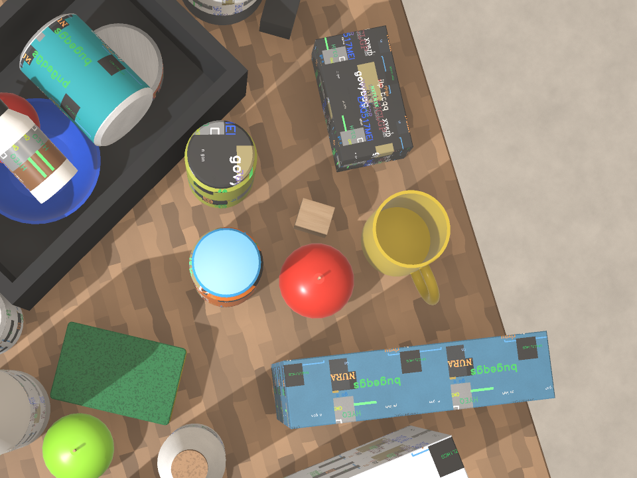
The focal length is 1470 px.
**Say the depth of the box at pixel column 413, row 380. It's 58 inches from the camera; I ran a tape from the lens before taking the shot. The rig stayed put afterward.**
It's 58 inches away.

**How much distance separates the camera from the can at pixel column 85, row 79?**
The depth is 67.1 inches.

